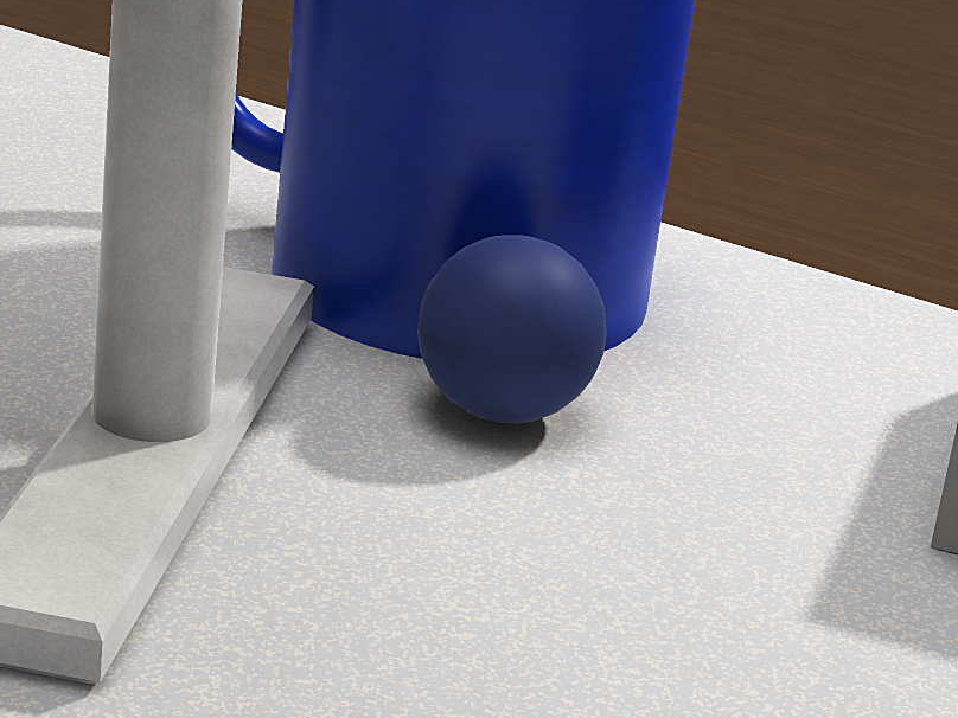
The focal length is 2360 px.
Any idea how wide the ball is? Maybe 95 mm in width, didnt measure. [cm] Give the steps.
Distance from the camera ≈ 49.1 cm
Opposite edges: (417, 328), (605, 328)
Span in pixels = 605 − 417 = 188 px
Actual span = distance from the camera × span in pixels ÷ focal length = 49.1 × 188 ÷ 2360 = 3.9 cm
